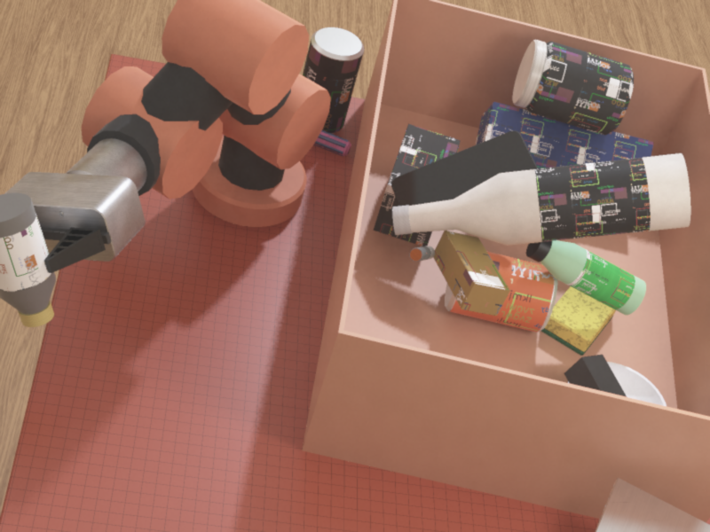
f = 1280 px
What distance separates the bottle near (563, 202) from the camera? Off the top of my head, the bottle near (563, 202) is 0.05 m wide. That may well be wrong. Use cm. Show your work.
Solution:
Actual span ≈ 7.5 cm
Edge pixels: (537, 169), (545, 242)
Span in pixels = √((545 − 537)² + (242 − 169)²) = 73 px
Distance = focal length × actual span / span in pixels = 1280 × 7.5 / 73 = 131.5 cm
